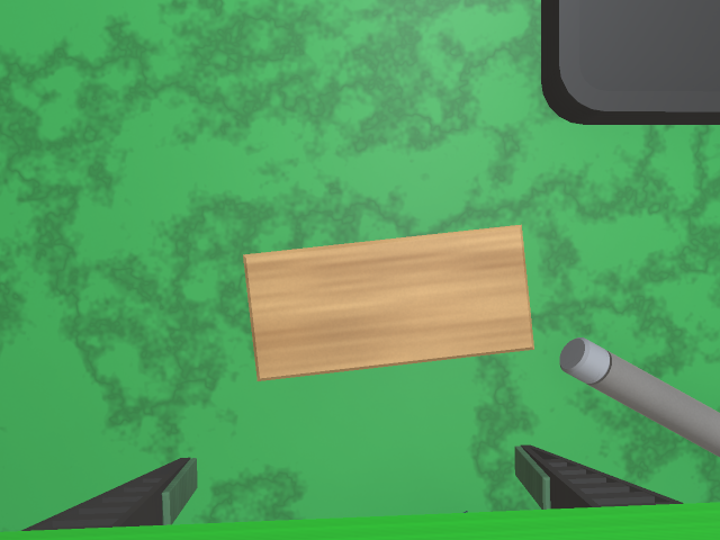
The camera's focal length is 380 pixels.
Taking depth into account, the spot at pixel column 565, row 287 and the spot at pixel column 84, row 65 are 19.7 cm apart.
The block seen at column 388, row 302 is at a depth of 11.8 cm.
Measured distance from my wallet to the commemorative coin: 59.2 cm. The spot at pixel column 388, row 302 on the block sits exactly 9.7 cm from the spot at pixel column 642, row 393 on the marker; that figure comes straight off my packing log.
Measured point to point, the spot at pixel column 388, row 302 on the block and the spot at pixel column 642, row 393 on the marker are 9.7 cm apart.
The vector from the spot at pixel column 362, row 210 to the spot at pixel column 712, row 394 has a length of 15.5 cm.
